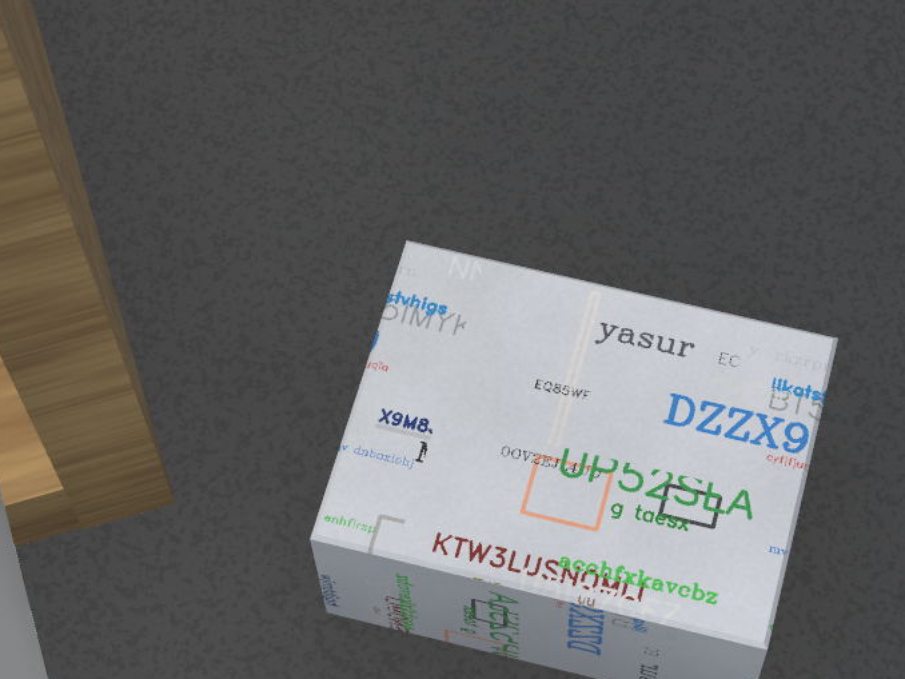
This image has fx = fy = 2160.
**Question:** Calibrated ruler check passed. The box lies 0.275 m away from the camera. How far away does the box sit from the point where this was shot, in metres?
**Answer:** 0.275 m from the camera.

